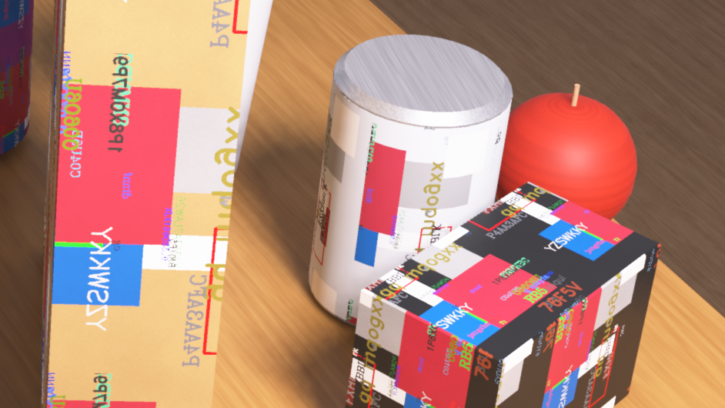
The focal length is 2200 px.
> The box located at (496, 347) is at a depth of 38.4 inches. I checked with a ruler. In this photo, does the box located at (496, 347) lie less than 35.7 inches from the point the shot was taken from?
Nope.
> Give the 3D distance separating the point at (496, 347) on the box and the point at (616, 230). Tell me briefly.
5 inches
